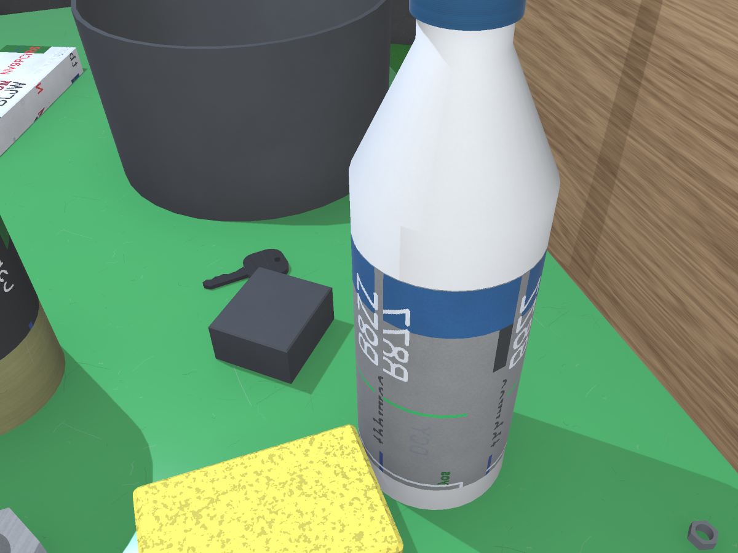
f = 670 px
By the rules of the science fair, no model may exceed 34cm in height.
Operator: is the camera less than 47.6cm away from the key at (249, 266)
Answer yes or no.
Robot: yes
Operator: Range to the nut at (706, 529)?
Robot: The z-distance from the camera to the nut at (706, 529) is 26.9cm.
